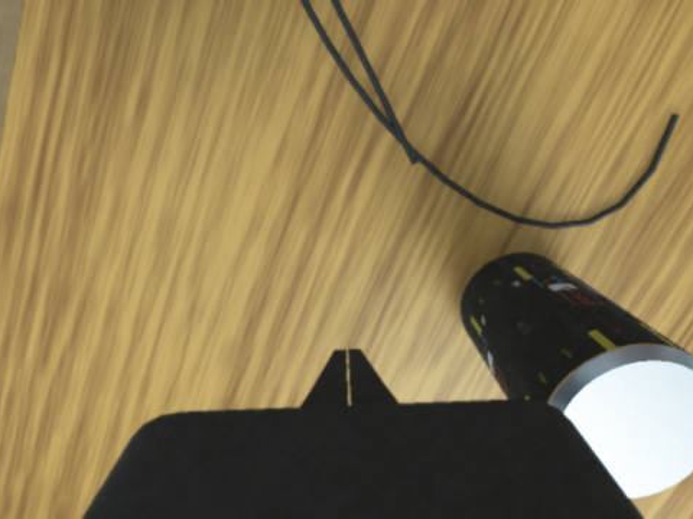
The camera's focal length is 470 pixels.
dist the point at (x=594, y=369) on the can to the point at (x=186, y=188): 214 millimetres
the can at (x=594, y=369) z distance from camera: 165 millimetres
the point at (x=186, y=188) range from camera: 261 millimetres
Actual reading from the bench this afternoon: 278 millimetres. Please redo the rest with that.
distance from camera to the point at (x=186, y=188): 278 millimetres
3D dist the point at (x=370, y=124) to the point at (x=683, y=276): 221 millimetres
